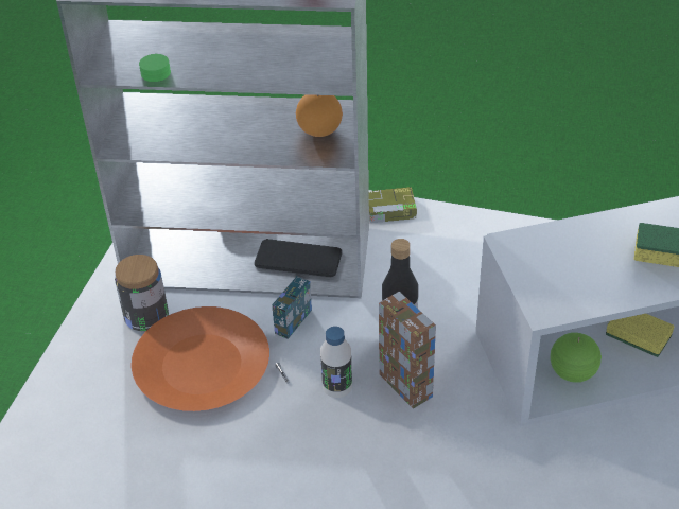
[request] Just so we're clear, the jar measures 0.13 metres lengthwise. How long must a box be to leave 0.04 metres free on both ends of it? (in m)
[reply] 0.21 metres
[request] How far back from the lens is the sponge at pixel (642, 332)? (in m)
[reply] Approx. 1.88 metres
